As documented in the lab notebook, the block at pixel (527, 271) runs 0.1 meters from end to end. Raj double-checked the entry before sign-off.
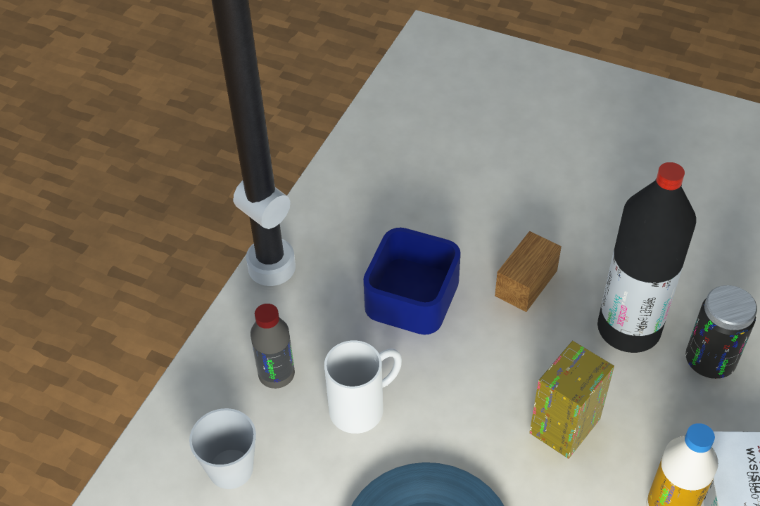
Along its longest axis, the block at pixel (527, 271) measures 0.1 meters.
